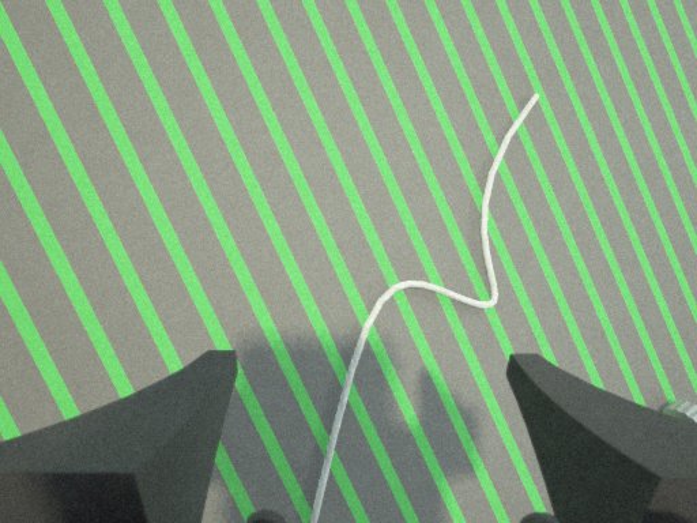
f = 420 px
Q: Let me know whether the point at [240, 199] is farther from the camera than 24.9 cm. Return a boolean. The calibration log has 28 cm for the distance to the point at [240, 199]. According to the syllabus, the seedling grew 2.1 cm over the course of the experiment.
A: true
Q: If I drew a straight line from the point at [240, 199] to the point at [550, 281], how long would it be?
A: about 24.9 cm
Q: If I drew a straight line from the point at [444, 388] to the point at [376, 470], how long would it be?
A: about 7.5 cm
